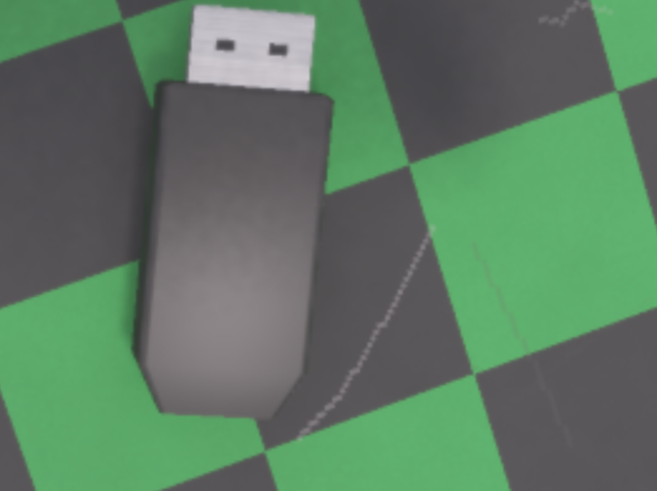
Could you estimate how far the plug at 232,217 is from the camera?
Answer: Depth: 6.8 in.
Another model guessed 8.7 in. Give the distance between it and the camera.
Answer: Depth: 6.8 in.
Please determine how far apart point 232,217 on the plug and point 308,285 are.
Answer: They're about 0.5 in apart.
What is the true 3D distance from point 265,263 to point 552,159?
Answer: About 1.6 in apart.
